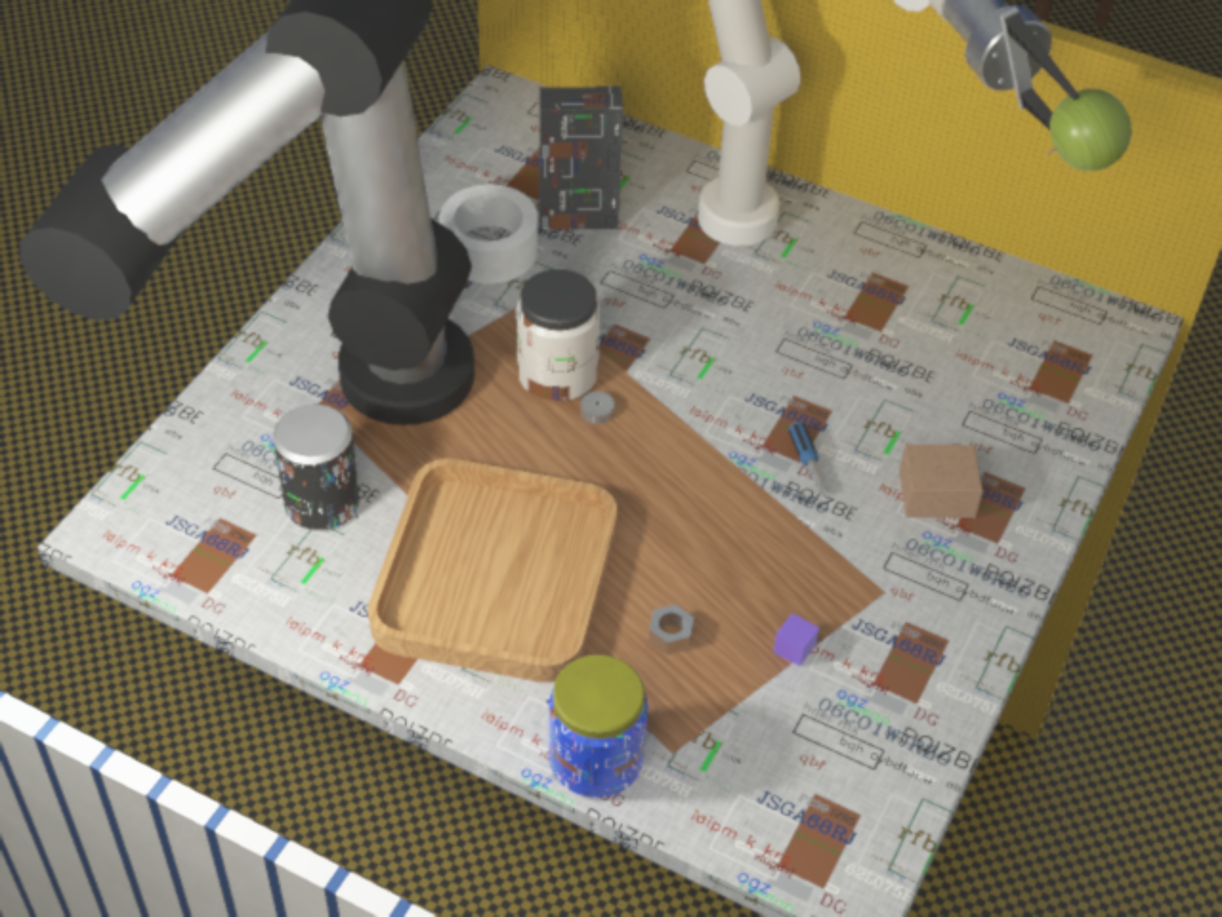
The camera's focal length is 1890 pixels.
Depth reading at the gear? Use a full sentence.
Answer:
Seen from the camera, the gear lies at a depth of 1.94m.
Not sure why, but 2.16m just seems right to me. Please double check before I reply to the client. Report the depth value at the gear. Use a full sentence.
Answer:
In camera coordinates, the gear has a depth of 1.94m.
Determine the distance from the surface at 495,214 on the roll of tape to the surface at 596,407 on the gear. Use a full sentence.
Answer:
The Euclidean distance from the surface at 495,214 on the roll of tape to the surface at 596,407 on the gear measures 0.31m.
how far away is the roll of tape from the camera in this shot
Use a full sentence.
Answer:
Along the camera's viewing axis, the roll of tape is 2.12m out.
